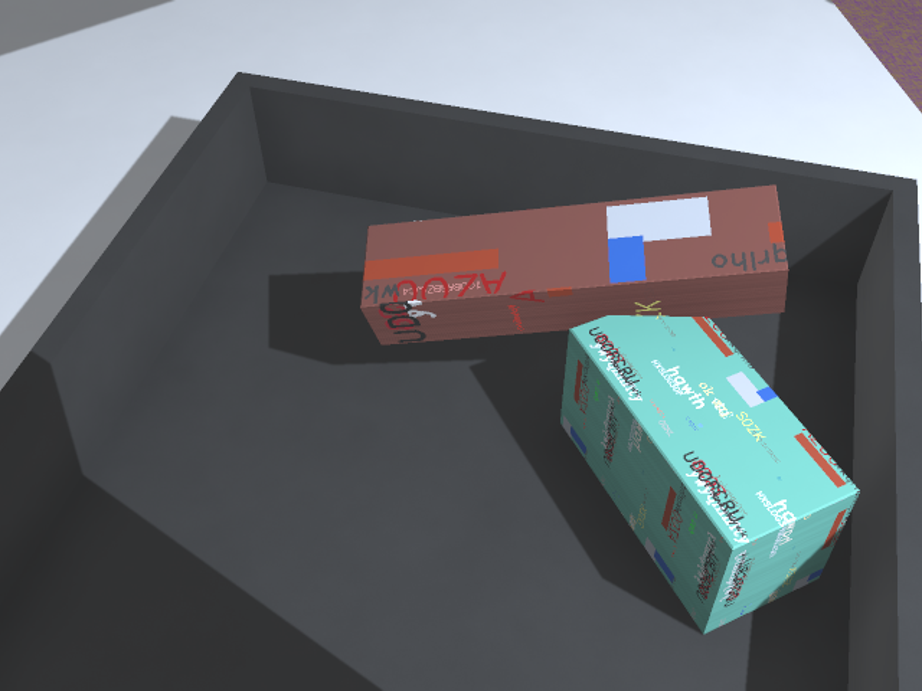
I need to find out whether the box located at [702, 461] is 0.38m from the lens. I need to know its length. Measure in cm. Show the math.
Distance from the camera ≈ 48.6 cm
Edges: (614, 315), (799, 588)
Span in the image = √((799 − 614)² + (588 − 315)²) = 330 px
Focal length ≈ 1050 px
True span = distance from the camera × span in the image ÷ focal length = 48.6 × 330 ÷ 1050 = 15.3 cm
